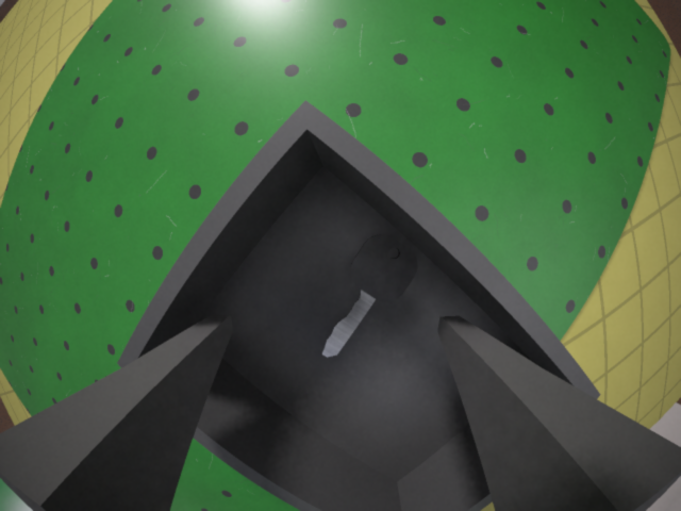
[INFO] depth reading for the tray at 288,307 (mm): 113
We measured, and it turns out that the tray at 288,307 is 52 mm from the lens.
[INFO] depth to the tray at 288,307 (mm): 52
